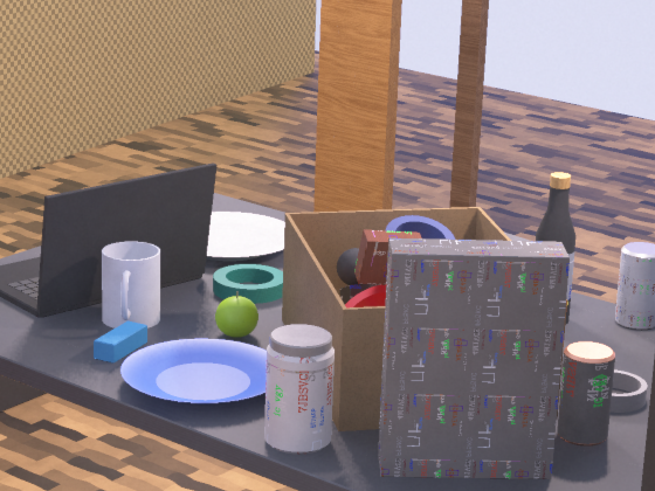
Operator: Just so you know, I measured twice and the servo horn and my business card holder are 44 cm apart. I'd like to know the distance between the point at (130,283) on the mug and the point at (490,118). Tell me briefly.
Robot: ~488 cm
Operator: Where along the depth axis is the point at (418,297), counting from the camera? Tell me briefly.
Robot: About 213 cm.
